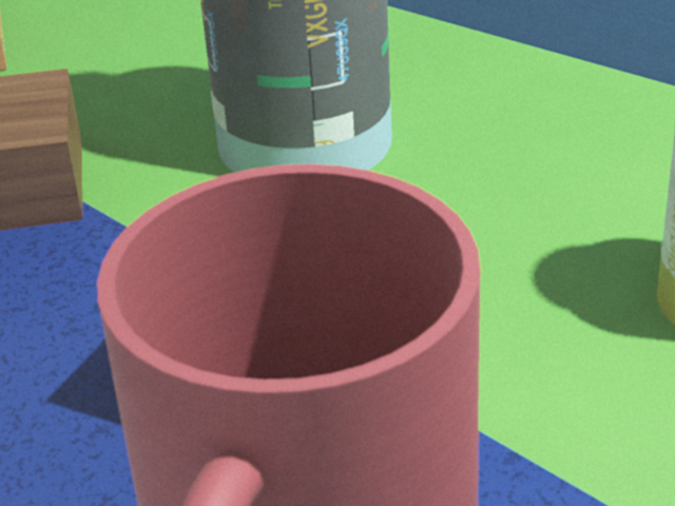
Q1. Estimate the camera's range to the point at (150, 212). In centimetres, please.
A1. around 25.8cm

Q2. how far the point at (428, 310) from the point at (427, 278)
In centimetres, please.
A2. around 0.8cm

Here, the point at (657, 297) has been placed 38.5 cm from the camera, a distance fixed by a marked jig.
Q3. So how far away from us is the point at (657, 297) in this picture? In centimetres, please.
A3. 38.5cm

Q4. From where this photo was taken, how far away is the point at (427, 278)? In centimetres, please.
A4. around 26.5cm

